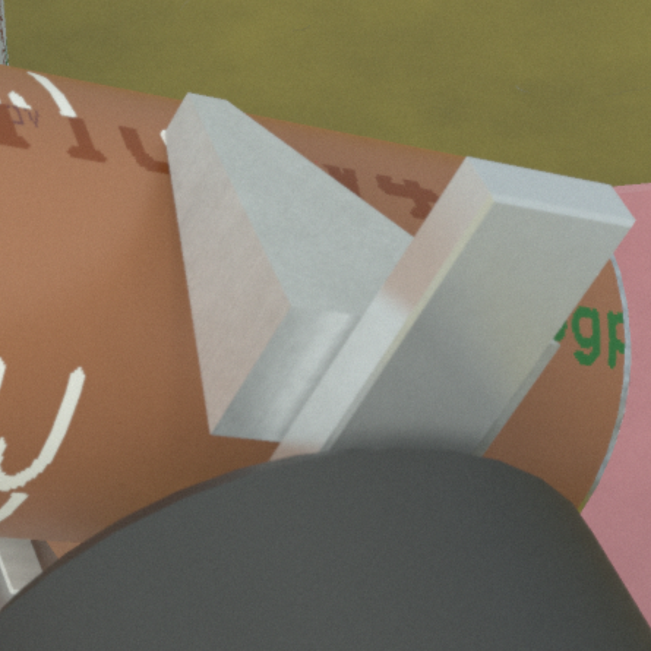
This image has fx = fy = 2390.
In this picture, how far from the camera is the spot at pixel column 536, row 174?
8.4 inches.

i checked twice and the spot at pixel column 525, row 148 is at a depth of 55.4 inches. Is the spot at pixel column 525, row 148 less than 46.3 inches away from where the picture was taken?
No.

